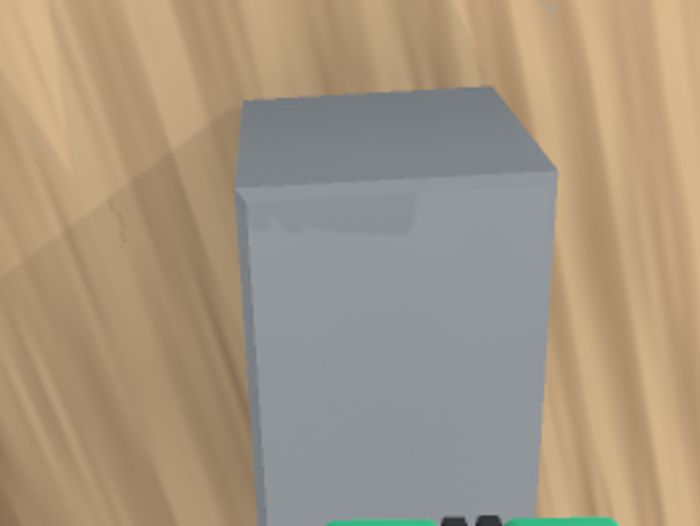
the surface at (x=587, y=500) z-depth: 17.5 centimetres.
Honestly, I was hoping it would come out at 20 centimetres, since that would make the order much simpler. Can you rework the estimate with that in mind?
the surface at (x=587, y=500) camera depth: 17.5 centimetres.
